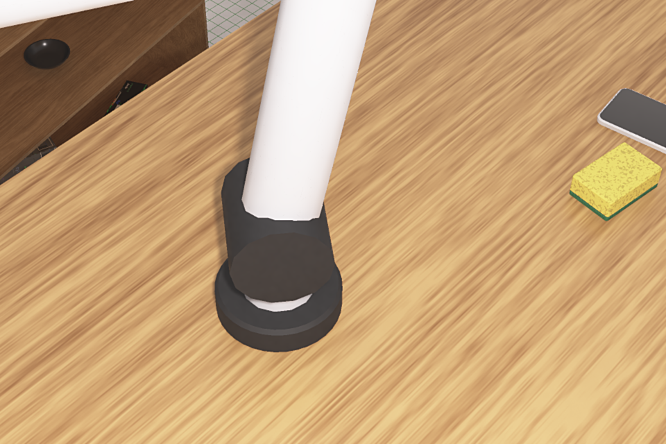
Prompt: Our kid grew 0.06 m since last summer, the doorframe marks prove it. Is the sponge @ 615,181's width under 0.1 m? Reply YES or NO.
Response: YES

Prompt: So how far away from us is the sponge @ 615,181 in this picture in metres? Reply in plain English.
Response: In camera coordinates, the sponge @ 615,181 has a depth of 1.36 m.

